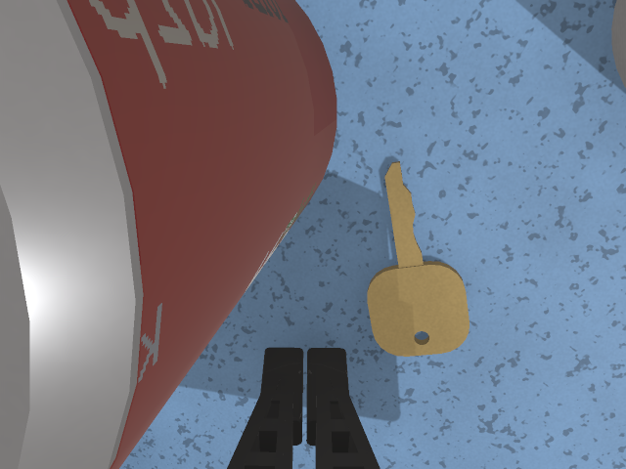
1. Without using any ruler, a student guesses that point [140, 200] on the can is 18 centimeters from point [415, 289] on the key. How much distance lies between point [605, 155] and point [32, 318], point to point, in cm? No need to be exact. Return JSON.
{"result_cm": 13}
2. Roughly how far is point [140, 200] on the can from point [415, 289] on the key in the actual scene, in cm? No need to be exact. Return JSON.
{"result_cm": 11}
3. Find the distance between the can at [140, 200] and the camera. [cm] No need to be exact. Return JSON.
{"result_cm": 3}
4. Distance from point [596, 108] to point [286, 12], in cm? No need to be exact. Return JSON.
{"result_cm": 8}
